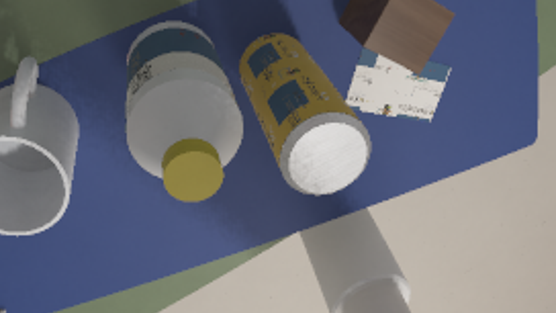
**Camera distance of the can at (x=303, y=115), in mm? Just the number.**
290

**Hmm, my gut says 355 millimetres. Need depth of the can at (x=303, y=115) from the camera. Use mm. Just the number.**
290

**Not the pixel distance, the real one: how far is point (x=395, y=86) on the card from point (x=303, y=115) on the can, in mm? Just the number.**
177

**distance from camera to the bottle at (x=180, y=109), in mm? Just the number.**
278

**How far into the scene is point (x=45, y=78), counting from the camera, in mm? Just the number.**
368

